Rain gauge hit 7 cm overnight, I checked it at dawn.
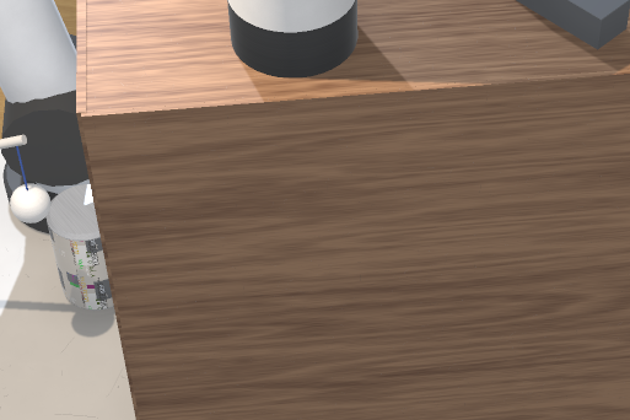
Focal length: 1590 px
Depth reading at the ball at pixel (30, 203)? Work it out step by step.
True size ~ 3.4 cm
Edges: (10, 203), (49, 203)
Size in the image = 49 - 10 = 39 px
Distance = focal length * true size / size in the image = 1590 * 3.4 / 39 = 138.6 cm
